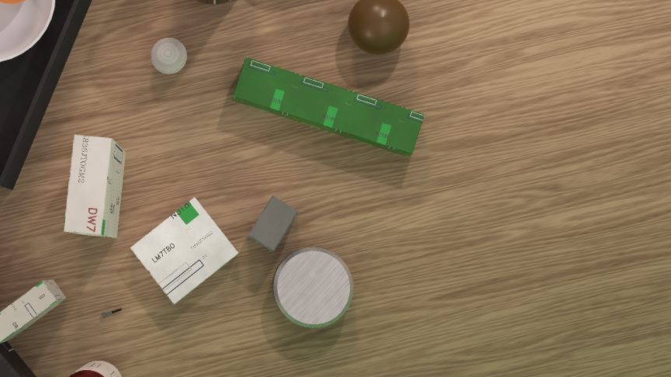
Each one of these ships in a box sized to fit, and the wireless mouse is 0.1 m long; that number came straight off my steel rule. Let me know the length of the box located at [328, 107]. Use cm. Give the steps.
Distance from the camera ≈ 144.0 cm
Edges: (238, 78), (417, 136)
Apparent size = √((417 - 238)² + (136 - 78)²) = 188 px
Focal length ≈ 1340 px
Actual size = distance from the camera · apparent size / focal length = 144.0 · 188 / 1340 = 20.2 cm
